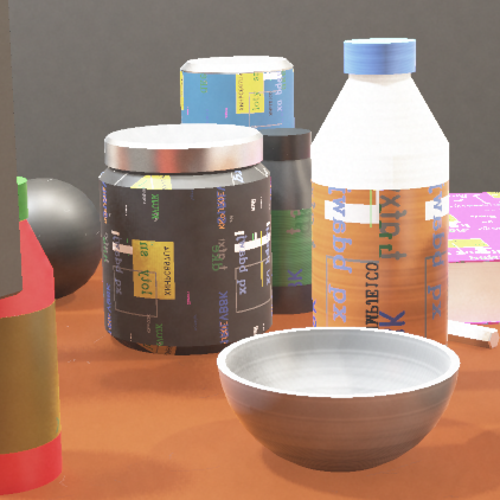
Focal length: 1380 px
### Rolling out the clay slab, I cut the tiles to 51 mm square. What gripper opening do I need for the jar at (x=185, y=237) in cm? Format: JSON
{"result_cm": 8}

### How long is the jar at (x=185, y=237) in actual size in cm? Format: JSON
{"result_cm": 11.4}

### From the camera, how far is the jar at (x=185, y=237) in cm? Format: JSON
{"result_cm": 62.7}

